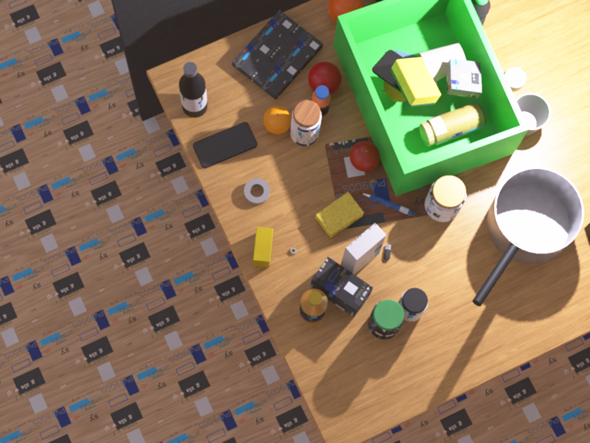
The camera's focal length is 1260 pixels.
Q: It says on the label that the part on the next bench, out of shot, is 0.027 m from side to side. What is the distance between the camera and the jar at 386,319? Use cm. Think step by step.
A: Real span ≈ 7.0 cm
Edge pixels: (371, 312), (400, 326)
Apparent span = sqrt((400 - 371)^2 + (326 - 312)^2) = 32 px
Depth = focal length * real span / apparent span = 1260 * 7.0 / 32 = 275.6 cm
